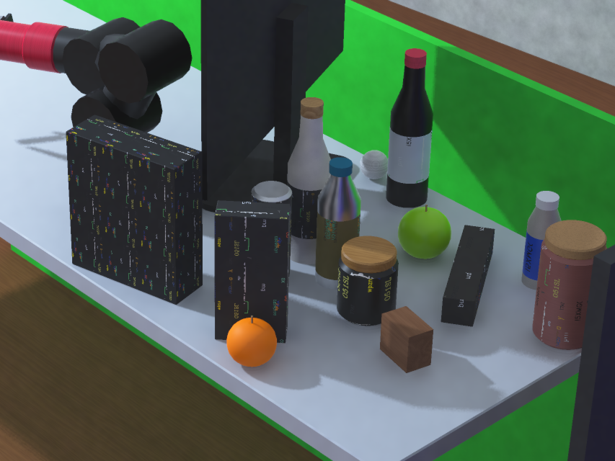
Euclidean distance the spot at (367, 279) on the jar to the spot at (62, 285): 1.69 m
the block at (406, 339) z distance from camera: 2.17 m
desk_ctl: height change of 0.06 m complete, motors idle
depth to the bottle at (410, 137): 2.48 m
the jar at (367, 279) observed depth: 2.24 m
